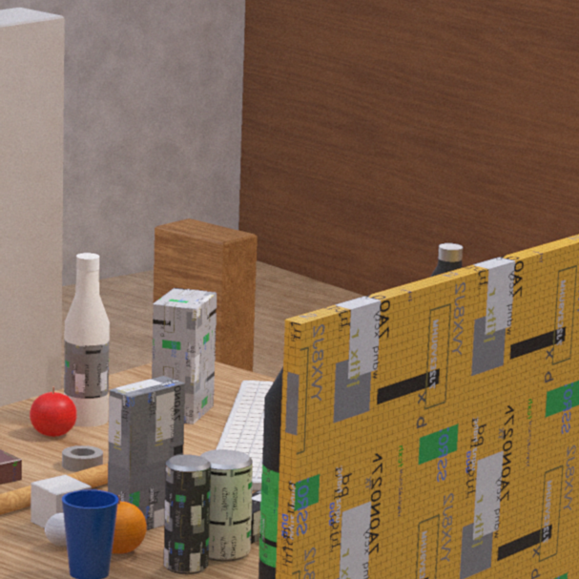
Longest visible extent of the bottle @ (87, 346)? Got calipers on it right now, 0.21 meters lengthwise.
0.21 meters.
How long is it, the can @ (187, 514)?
0.12 meters end to end.
